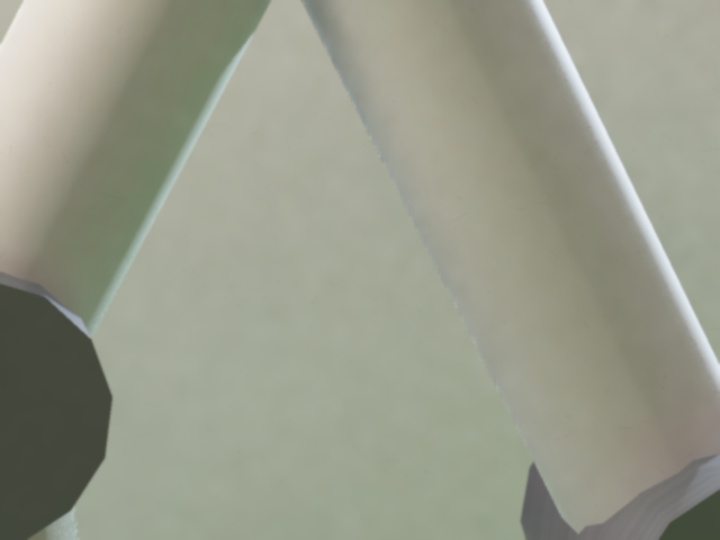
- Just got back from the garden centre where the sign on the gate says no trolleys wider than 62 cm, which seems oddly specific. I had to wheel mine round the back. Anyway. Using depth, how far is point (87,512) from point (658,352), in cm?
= 53.6
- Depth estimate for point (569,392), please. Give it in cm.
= 58.3
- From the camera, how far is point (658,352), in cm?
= 58.3
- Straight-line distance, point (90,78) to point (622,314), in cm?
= 15.3
